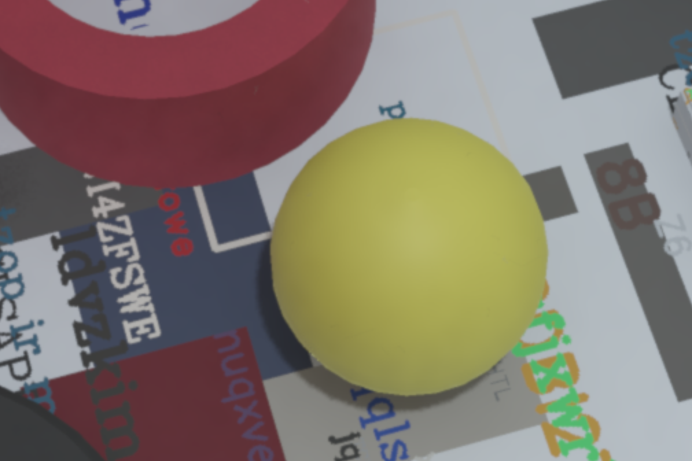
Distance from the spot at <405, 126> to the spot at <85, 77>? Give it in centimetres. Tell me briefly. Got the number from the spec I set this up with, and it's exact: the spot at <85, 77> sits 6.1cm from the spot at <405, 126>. 6.1cm, going by the figure you gave.
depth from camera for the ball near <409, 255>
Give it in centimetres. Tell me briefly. Depth: 34.5cm.
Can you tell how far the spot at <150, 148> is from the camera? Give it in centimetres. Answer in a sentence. That's 39cm.
